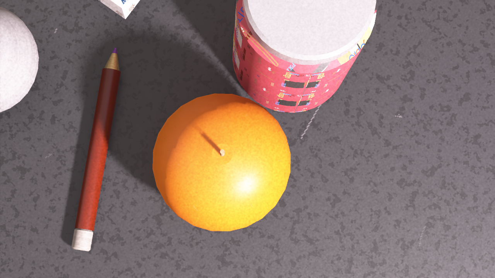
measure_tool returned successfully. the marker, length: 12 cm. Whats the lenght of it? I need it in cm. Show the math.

Real size = 12.0 cm (given)
There's nothing to calculate: the length is 12.0 cm.
